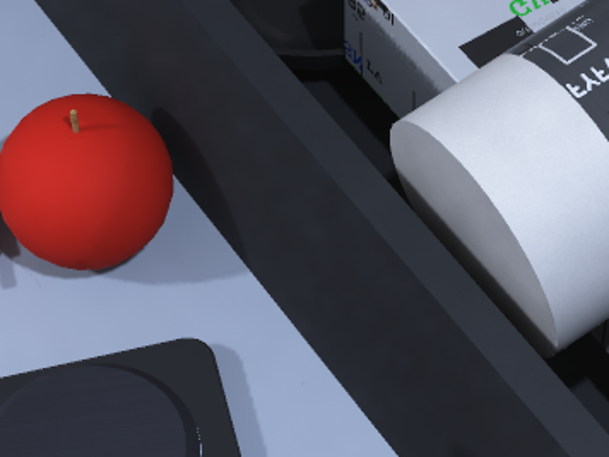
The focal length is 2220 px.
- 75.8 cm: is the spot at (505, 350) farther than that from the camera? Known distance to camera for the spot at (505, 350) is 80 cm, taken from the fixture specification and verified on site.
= yes
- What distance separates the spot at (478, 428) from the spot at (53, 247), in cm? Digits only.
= 22.2
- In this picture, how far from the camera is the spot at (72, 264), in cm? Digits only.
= 97.1
